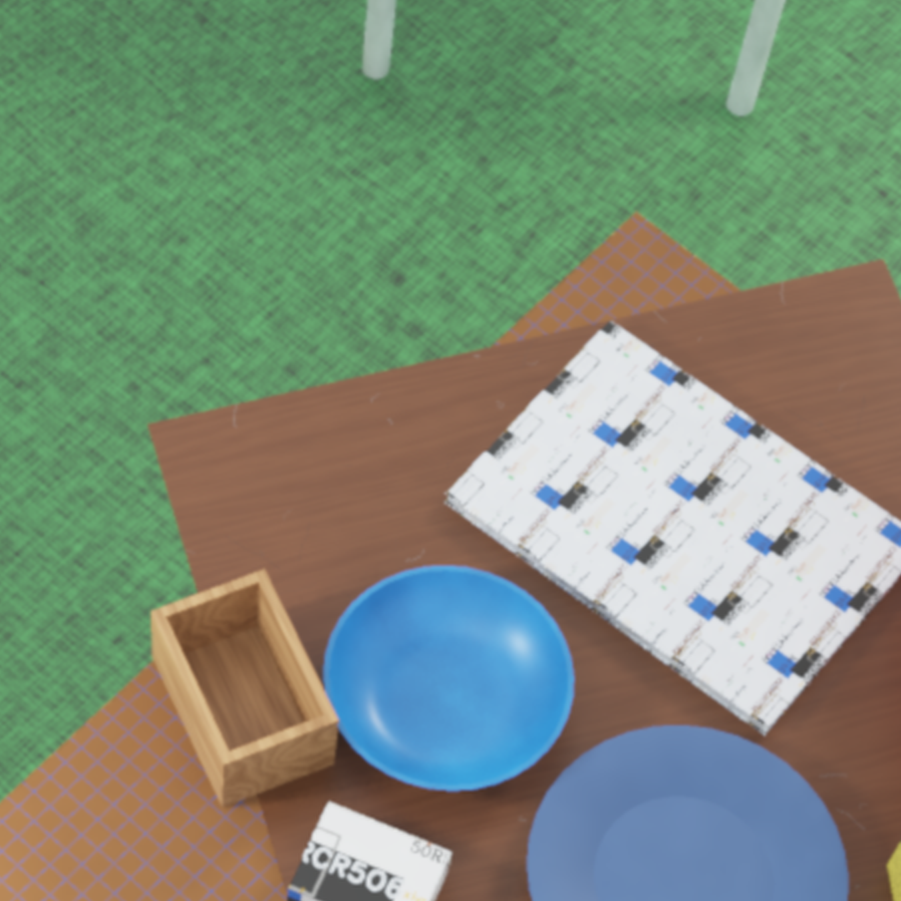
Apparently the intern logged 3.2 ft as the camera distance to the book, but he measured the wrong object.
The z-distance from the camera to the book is 5.2 ft.
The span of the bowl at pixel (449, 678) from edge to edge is 0.5 ft.
